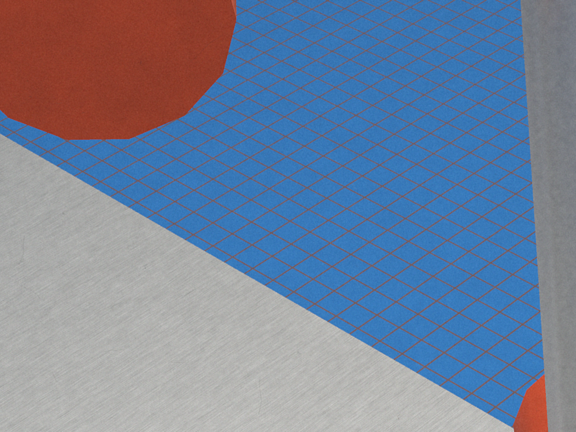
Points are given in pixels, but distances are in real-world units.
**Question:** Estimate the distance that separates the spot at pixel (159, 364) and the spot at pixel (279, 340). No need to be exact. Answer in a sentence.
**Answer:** From the spot at pixel (159, 364) to the spot at pixel (279, 340) it is 8 cm.

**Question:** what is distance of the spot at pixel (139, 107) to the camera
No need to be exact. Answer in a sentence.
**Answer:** The spot at pixel (139, 107) has a depth from the camera of 75 cm.

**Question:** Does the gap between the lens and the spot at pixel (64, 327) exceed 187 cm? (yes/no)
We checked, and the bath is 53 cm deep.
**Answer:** No

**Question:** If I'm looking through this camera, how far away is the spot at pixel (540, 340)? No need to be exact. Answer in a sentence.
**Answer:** The z-distance from the camera to the spot at pixel (540, 340) is 272 cm.

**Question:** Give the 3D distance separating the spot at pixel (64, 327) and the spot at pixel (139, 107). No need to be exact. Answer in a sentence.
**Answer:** The vector from the spot at pixel (64, 327) to the spot at pixel (139, 107) has a length of 56 cm.

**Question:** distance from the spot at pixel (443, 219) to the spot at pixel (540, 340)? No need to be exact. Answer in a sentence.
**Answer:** Going straight from the spot at pixel (443, 219) to the spot at pixel (540, 340) covers 30 cm.

